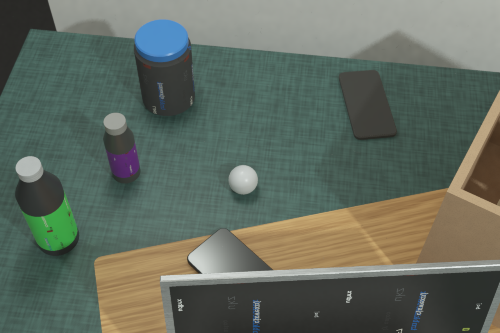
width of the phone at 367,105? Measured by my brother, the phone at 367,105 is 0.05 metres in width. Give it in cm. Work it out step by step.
Actual size ~ 5.0 cm (as stated)
There's nothing to calculate: the width is 5.0 cm.
